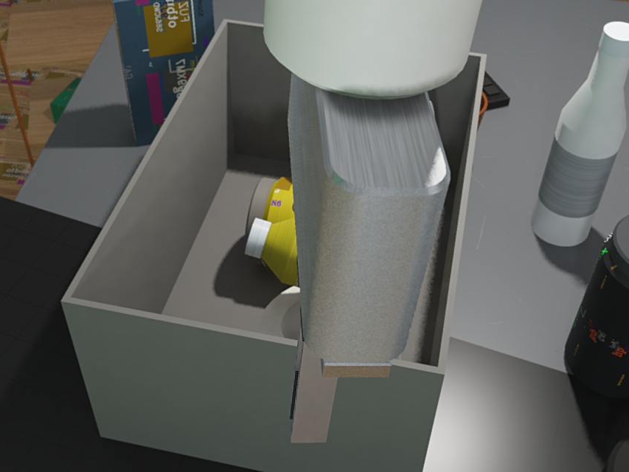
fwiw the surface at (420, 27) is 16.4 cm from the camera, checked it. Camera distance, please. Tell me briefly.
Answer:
16.4 cm.
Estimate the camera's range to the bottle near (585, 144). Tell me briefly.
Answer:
It's 67.5 cm away.
